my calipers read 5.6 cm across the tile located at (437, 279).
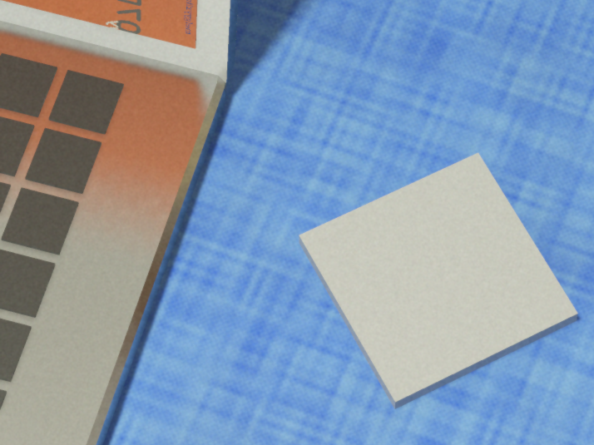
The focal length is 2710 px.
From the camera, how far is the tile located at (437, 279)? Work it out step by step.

Actual span = 5.6 cm (from the question)
Edges: (345, 322), (528, 233)
Span in pixels = sqrt((528 - 345)^2 + (322 - 233)^2) = 203 px
Depth = focal length * actual span / span in pixels = 2710 * 5.6 / 203 = 74.8 cm
